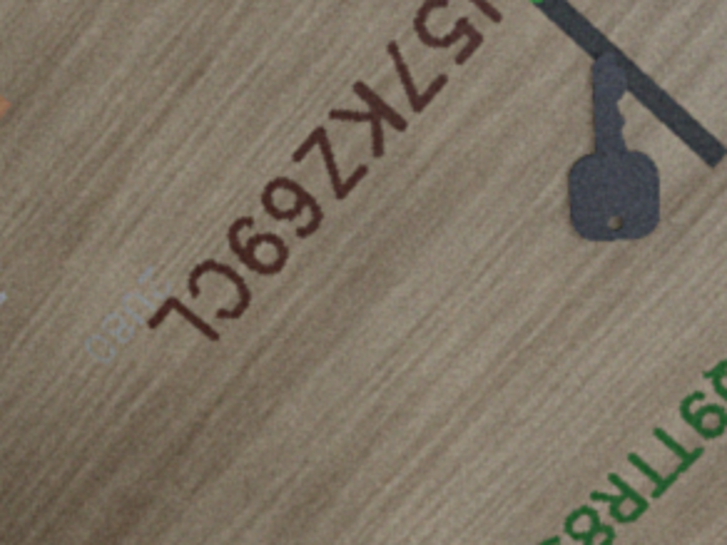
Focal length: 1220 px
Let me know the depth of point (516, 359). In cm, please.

about 32.8 cm

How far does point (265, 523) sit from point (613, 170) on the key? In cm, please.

about 13.7 cm

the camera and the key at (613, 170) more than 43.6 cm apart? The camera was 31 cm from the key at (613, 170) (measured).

no

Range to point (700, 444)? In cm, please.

about 32.7 cm

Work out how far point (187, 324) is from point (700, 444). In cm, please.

about 14.2 cm

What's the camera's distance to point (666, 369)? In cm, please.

about 32.3 cm

